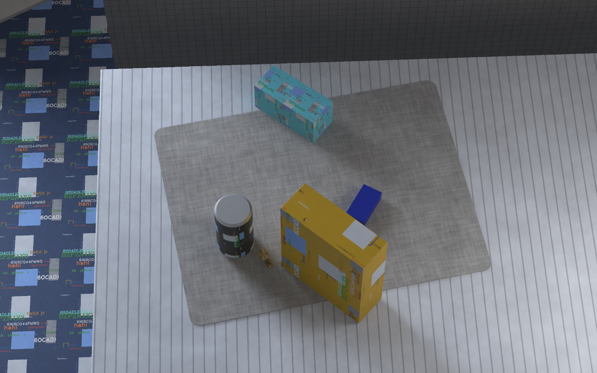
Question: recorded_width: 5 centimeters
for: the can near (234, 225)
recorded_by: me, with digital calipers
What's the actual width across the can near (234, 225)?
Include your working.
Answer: True span = 5.0 cm, as given
There's nothing to calculate: the width is 5.0 cm.
